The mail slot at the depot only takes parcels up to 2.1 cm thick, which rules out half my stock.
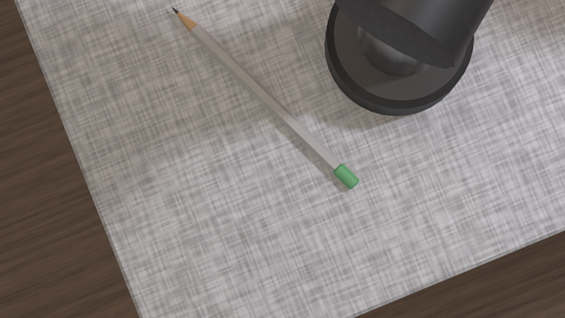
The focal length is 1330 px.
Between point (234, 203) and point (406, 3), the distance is 23 cm.
